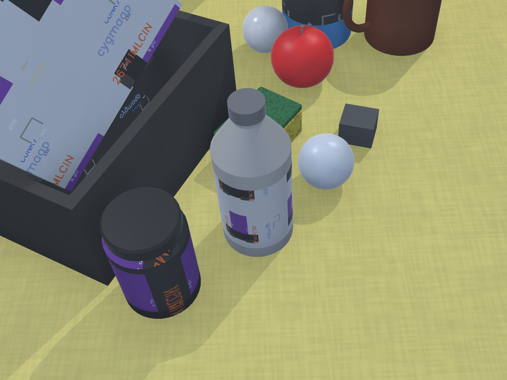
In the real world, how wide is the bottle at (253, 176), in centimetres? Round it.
7
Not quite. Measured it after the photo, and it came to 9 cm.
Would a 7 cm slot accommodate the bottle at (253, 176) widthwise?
no
